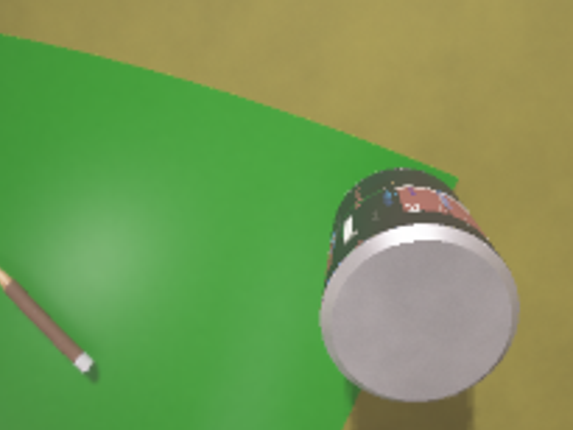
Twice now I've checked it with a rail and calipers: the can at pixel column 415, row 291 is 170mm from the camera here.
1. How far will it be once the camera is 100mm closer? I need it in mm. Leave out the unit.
70
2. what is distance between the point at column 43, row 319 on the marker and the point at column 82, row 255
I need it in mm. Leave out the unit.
54
